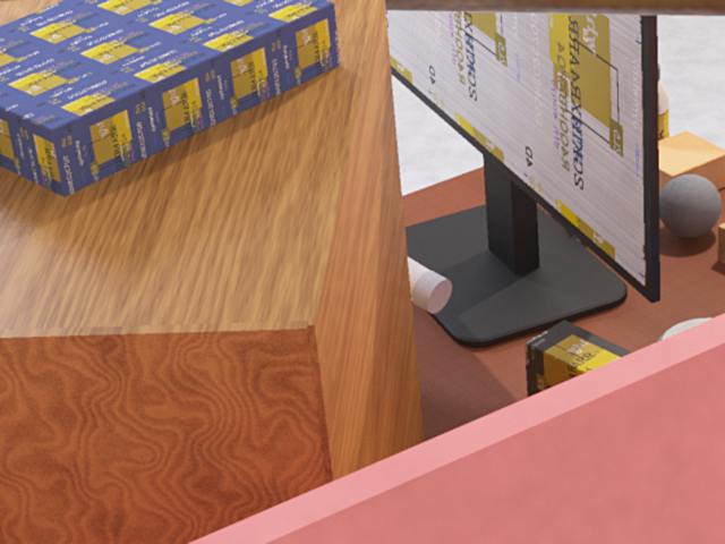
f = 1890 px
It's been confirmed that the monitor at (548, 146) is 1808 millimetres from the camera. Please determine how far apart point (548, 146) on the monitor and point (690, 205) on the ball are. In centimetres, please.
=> 28.1
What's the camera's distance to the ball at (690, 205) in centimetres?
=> 202.4
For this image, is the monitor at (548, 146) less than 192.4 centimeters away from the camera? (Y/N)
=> Y
